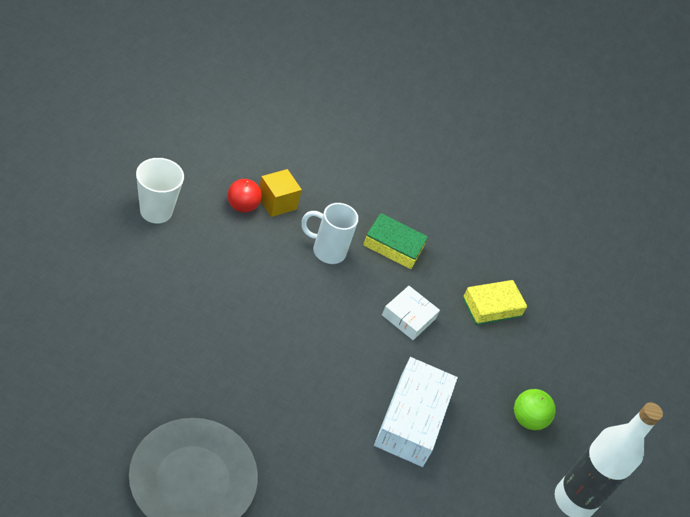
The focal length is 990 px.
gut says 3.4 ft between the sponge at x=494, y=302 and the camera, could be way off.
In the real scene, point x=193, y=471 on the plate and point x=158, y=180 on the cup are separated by 1.9 ft, point to point.
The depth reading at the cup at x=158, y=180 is 6.2 ft.
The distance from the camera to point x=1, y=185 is 6.2 ft.
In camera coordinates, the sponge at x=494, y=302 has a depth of 6.3 ft.
